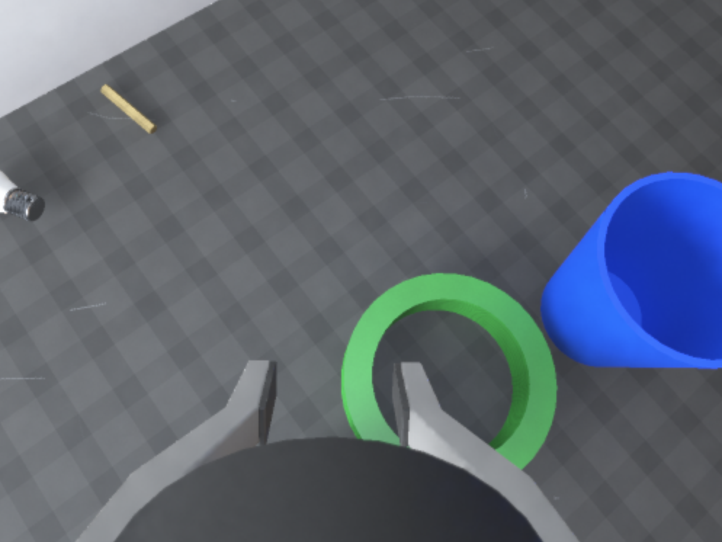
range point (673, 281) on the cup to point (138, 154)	29.1 cm
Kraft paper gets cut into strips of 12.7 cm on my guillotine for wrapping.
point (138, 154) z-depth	31.9 cm
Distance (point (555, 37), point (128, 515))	37.1 cm
